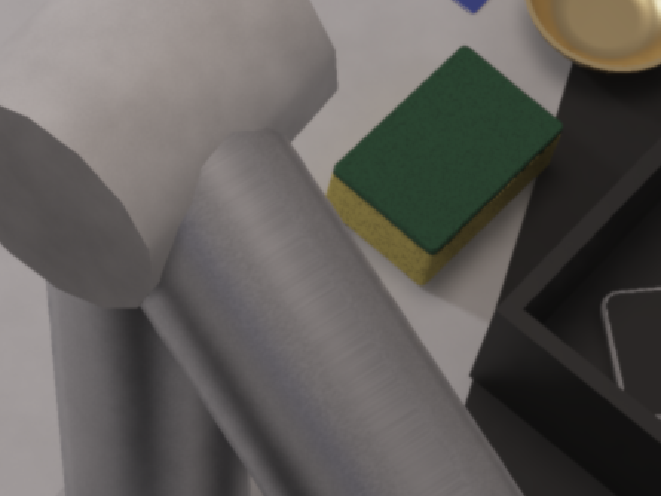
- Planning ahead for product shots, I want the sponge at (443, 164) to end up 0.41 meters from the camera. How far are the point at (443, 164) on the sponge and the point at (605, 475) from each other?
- 0.18 meters.
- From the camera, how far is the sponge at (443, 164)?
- 2.05 meters.
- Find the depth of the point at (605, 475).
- 2.02 meters.
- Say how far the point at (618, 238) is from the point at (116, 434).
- 0.47 meters.
